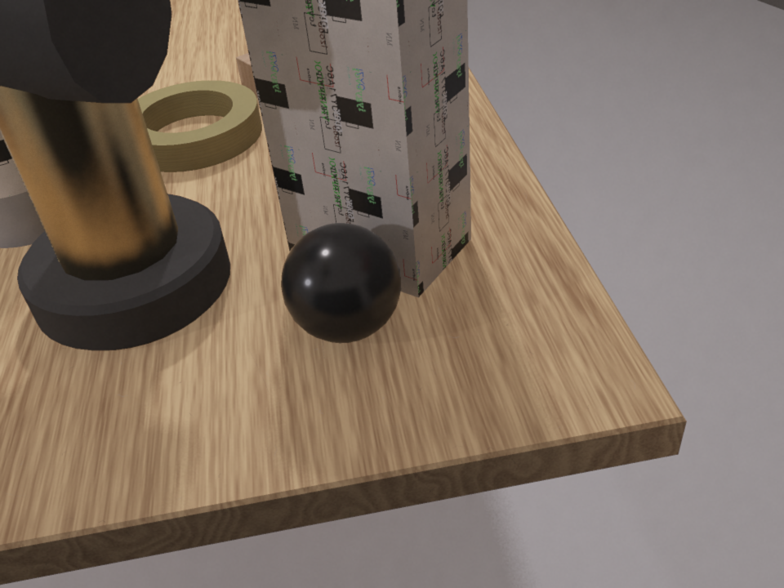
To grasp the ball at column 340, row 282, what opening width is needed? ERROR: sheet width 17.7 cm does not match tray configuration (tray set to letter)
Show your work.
Depth: about 41.1 cm
Edge pixels: (281, 282), (400, 282)
Span in the image = 400 - 281 = 119 px
Focal length: about 770 px
True span = depth * span in the image / focal length = 41.1 * 119 / 770 = 6.4 cm
